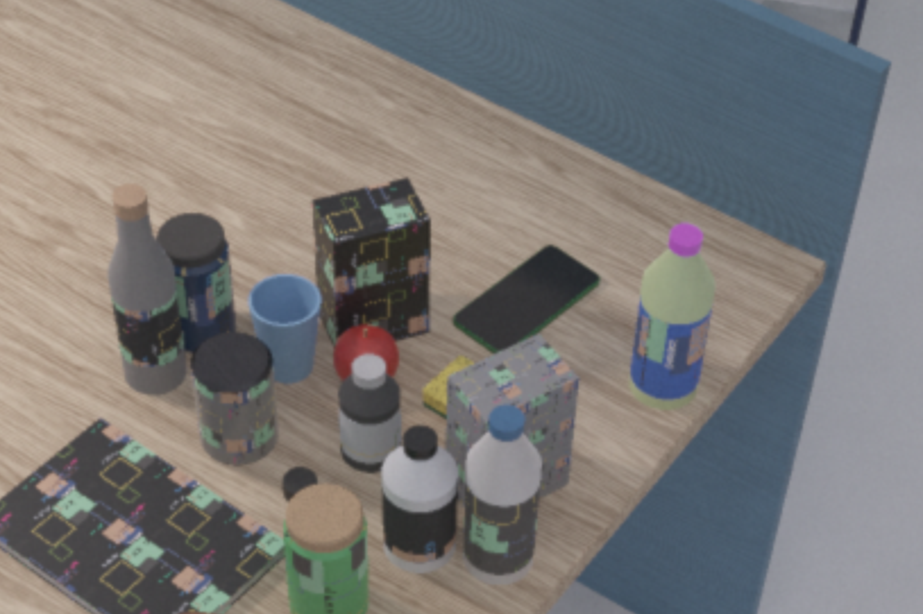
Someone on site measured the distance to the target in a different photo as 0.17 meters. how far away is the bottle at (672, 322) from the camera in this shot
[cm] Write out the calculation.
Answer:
True size ~ 6.5 cm
Edges: (638, 311), (707, 321)
Size in pixels = sqrt((707 - 638)**2 + (321 - 311)**2) = 70 px
Focal length ~ 1960 px
Distance from the camera = focal length * true size / size in pixels = 1960 * 6.5 / 70 = 182.0 cm
